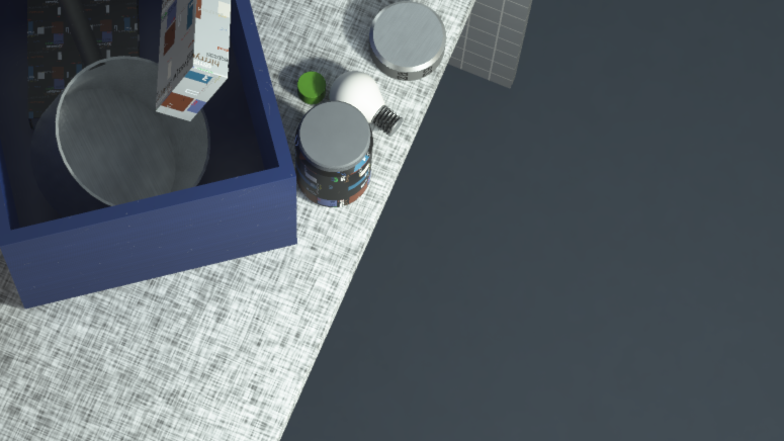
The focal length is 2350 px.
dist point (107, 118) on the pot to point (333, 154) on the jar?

0.26 m

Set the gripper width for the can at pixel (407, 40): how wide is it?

0.08 m

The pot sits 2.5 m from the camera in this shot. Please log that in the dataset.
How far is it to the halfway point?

1.25 m

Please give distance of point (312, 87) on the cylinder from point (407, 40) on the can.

0.12 m

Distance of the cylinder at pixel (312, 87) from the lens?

2.55 m

